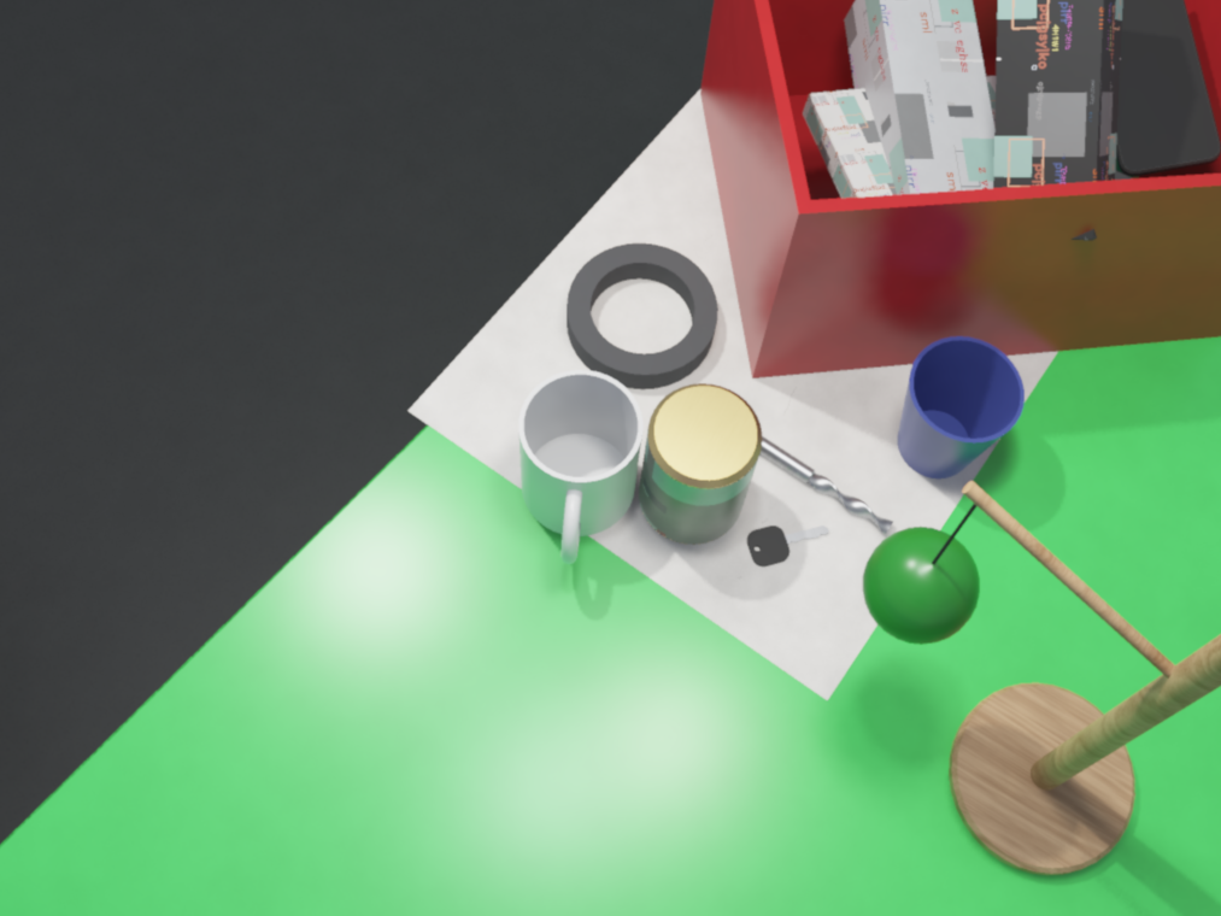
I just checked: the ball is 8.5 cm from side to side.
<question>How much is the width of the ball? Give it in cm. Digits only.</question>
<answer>8.5</answer>
